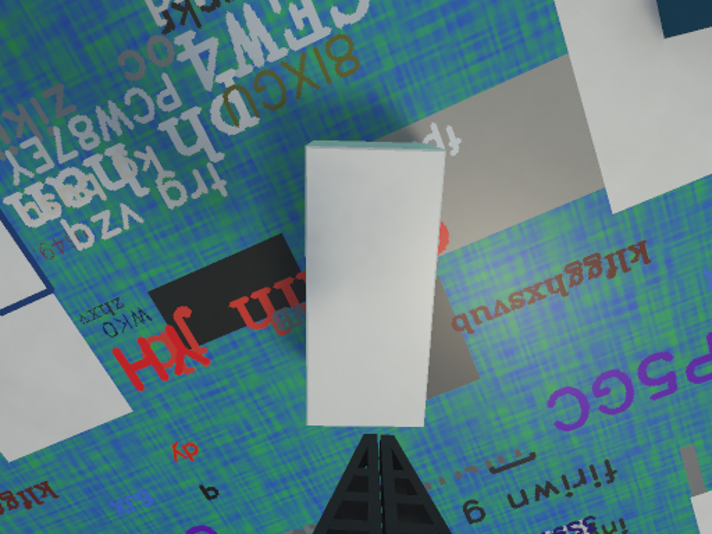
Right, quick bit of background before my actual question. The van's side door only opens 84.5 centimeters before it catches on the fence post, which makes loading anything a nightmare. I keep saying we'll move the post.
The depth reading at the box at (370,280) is 19.6 centimeters.
